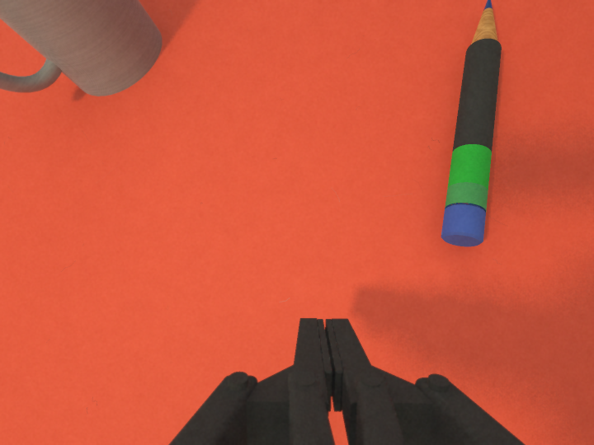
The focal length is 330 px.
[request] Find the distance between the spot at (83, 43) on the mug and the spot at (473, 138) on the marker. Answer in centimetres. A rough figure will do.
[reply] 23 cm
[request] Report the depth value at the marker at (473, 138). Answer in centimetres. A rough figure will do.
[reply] 14 cm
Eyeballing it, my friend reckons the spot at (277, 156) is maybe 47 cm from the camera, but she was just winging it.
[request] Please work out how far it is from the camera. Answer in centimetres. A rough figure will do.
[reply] 18 cm
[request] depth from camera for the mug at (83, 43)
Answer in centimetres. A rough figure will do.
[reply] 20 cm
